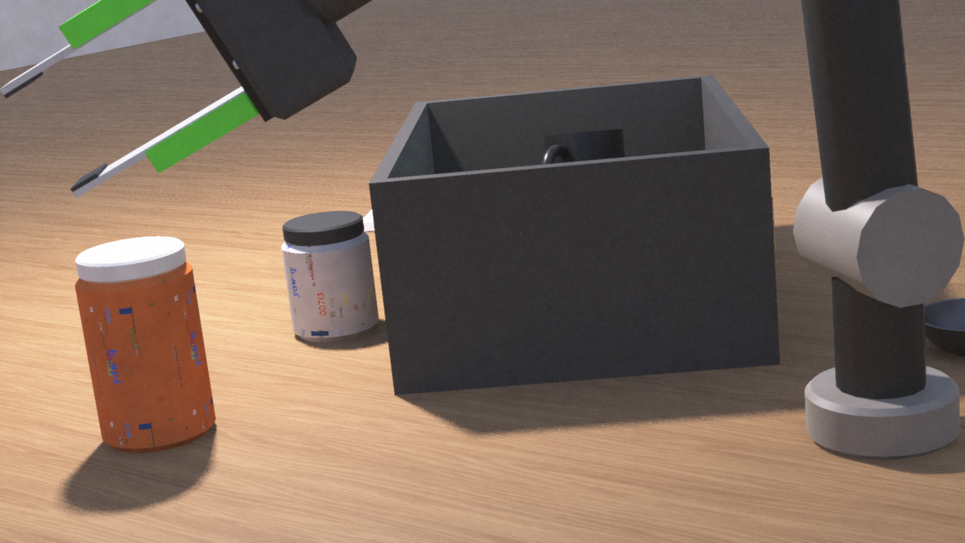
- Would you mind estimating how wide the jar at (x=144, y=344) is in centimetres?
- 8.4 centimetres
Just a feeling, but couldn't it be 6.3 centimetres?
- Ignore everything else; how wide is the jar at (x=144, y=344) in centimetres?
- 8.4 centimetres
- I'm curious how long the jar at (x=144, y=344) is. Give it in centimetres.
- 15.9 centimetres
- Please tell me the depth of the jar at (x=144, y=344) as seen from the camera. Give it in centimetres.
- 106.3 centimetres
